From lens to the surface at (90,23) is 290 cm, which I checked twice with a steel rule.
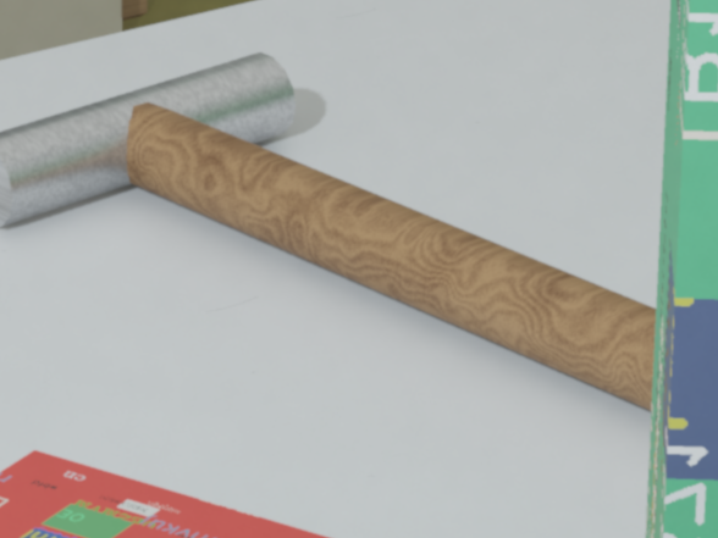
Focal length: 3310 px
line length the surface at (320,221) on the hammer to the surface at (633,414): 12 cm.
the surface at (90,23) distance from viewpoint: 290 cm.
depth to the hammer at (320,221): 94 cm.
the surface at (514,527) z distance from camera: 82 cm.
